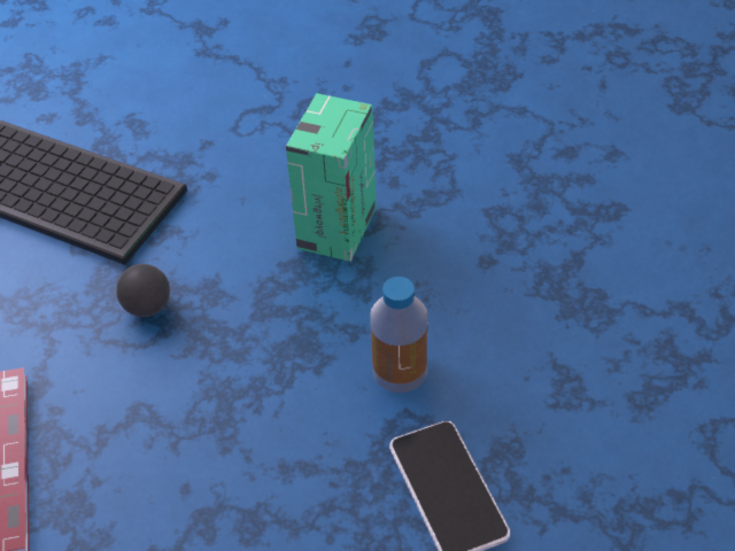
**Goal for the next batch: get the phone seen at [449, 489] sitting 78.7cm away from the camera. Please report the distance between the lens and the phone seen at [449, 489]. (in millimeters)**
1145

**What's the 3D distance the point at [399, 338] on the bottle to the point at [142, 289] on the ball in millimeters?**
287

